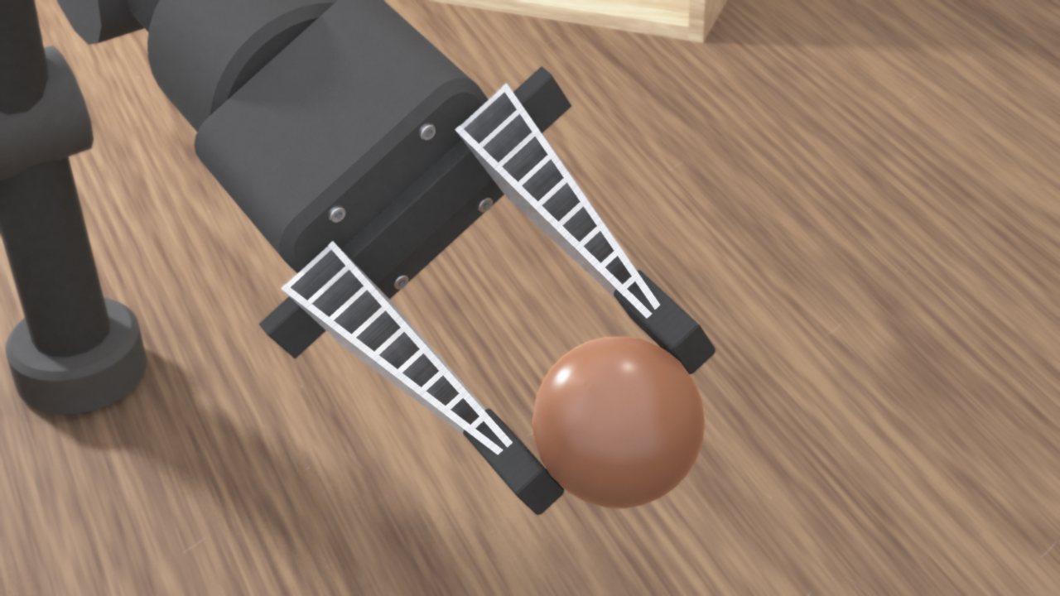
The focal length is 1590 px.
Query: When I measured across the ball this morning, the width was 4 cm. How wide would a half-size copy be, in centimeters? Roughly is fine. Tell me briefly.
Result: That would be 2 cm.
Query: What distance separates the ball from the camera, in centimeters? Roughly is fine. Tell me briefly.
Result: Depth: 36 cm.
